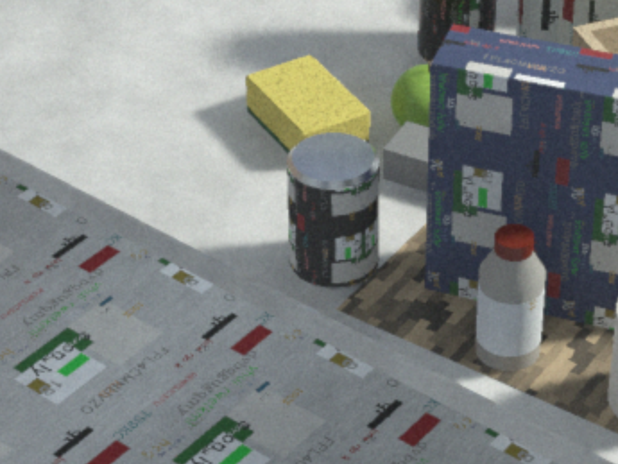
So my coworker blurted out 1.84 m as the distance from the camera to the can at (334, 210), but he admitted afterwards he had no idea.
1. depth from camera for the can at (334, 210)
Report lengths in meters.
About 1.6 m.
